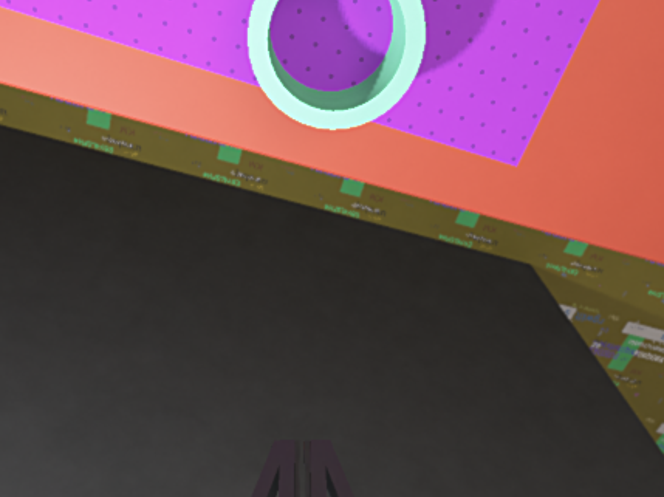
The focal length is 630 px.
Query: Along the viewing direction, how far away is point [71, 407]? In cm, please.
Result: approximately 62cm
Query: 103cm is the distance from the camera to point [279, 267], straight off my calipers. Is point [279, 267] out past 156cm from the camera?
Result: no
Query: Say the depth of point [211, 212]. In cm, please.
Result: approximately 113cm
